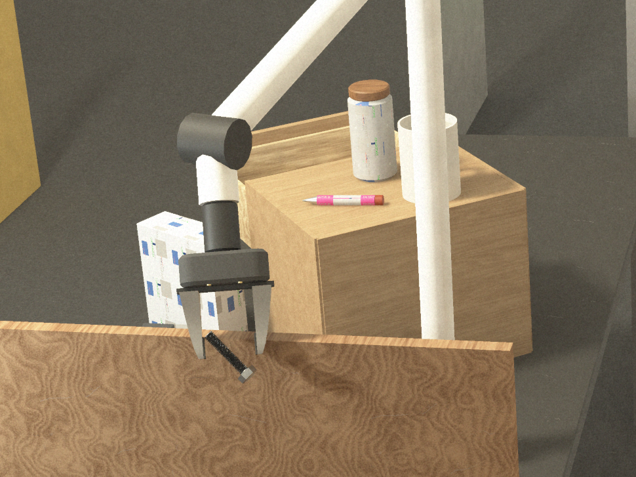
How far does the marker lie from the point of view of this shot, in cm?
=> Approximately 269 cm
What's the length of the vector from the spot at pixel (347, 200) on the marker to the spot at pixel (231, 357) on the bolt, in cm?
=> Approximately 70 cm
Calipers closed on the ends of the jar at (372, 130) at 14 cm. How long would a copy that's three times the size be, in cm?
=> 42 cm
